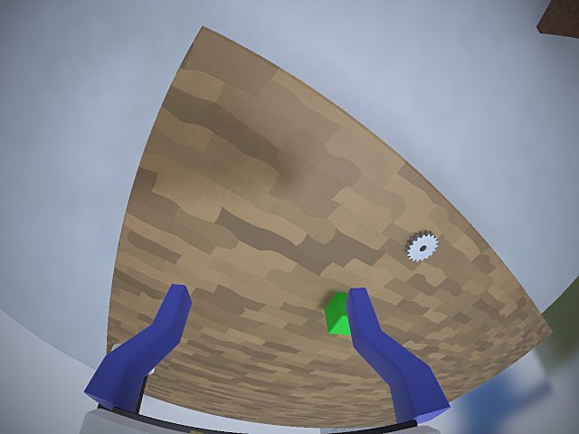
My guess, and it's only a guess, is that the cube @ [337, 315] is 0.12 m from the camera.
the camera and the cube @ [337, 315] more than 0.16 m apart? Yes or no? Yes.
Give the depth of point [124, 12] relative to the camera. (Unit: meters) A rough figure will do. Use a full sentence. Point [124, 12] has a depth from the camera of 0.72 m.
